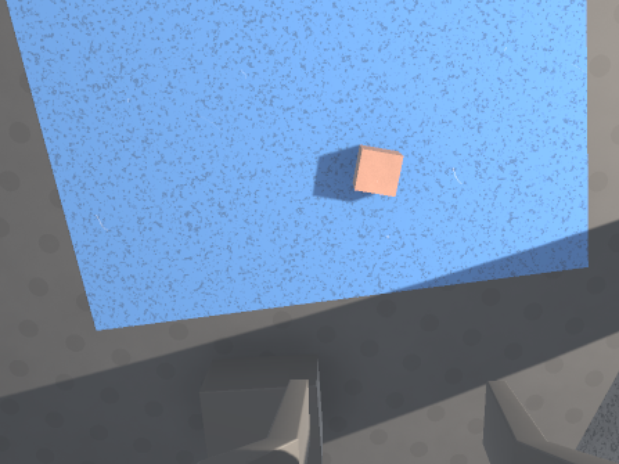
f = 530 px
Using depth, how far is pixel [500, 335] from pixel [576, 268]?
7.5 cm

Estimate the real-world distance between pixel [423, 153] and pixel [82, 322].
27.7 cm

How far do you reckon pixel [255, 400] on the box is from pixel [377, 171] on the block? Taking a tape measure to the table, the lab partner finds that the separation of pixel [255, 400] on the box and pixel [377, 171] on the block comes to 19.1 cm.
19.1 cm

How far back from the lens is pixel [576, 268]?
41.2 cm

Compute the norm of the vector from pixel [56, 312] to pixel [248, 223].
17.3 cm

